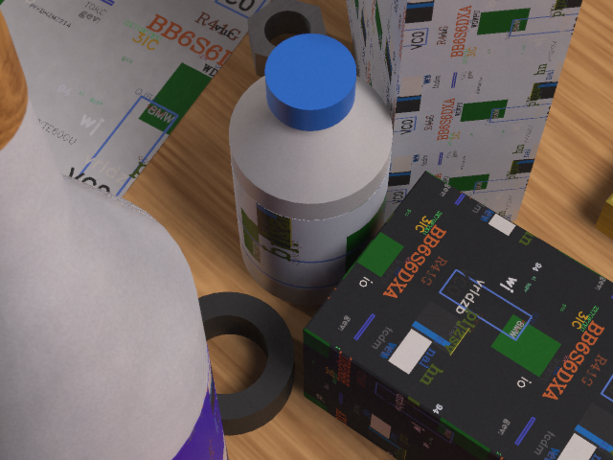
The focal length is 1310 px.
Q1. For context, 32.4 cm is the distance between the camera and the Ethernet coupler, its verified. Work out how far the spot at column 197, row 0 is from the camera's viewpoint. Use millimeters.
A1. 594 millimeters

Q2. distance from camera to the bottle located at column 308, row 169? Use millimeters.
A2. 442 millimeters

